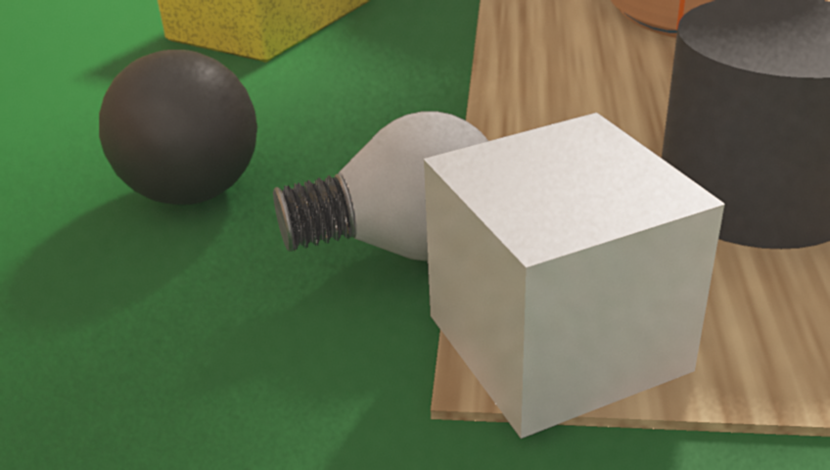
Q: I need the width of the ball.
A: 1.7 inches
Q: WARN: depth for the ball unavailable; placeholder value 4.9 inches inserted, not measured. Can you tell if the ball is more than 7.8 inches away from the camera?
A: yes
